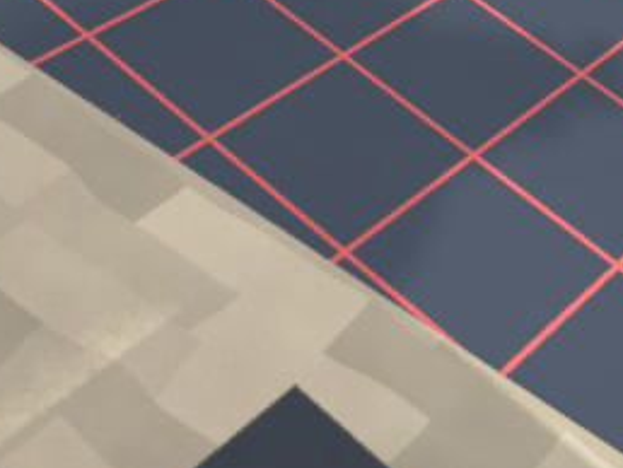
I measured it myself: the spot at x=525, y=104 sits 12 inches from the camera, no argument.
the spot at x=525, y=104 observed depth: 12 inches
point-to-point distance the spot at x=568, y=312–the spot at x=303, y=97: 4 inches
